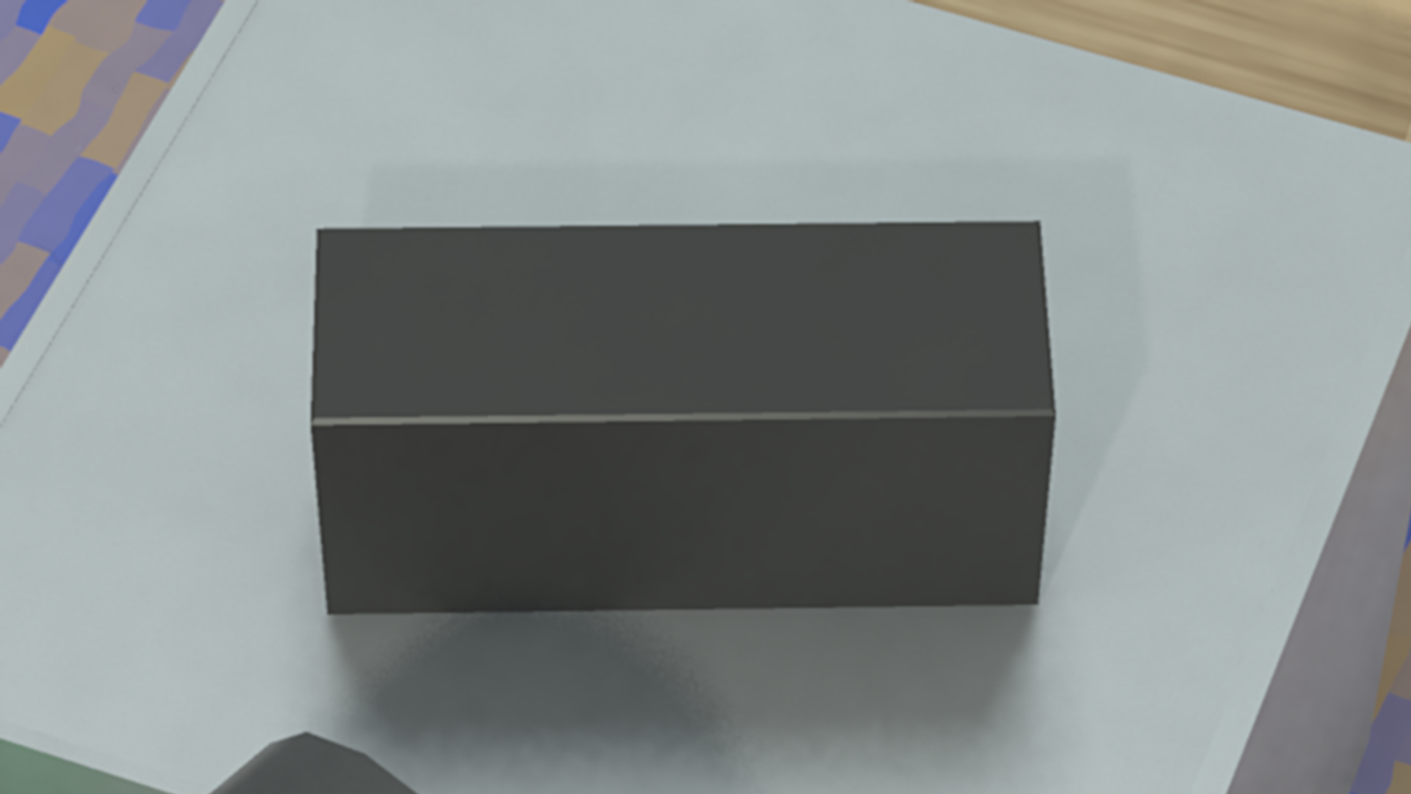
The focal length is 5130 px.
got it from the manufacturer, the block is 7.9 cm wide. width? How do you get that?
Real size = 7.9 cm (as stated)
So the width is 7.9 cm.
